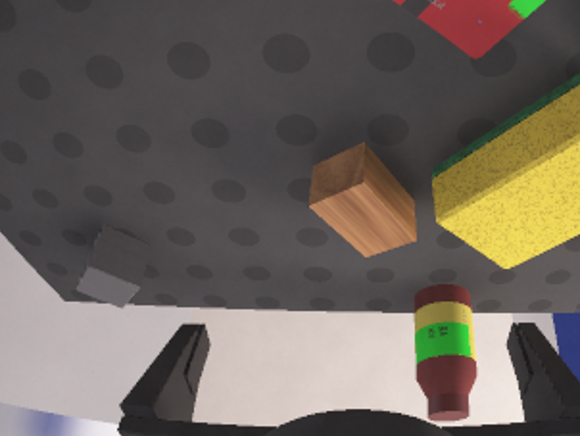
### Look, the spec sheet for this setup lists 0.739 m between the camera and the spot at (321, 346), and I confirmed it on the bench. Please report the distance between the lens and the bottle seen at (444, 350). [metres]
The depth is 0.303 m.

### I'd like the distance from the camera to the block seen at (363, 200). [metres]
0.23 m from the camera.

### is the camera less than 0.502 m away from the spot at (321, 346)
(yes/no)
No

